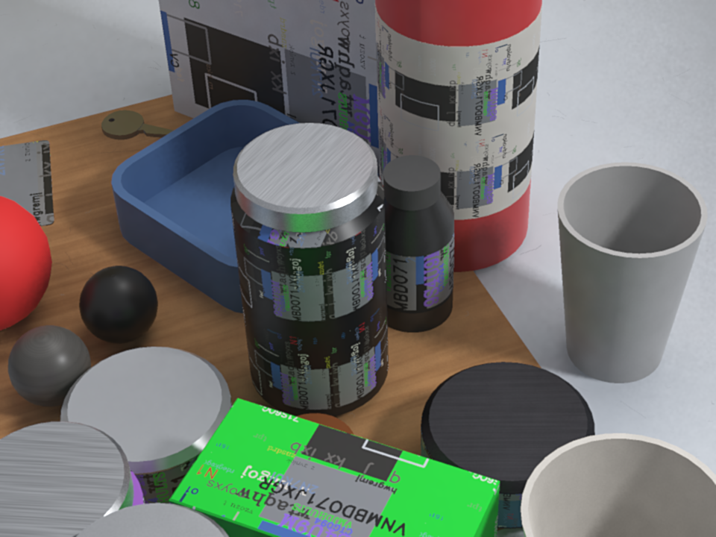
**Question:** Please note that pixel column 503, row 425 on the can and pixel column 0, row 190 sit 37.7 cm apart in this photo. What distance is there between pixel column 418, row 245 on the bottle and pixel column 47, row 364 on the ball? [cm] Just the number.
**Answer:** 20

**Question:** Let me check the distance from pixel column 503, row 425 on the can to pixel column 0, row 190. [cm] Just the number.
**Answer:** 37.7

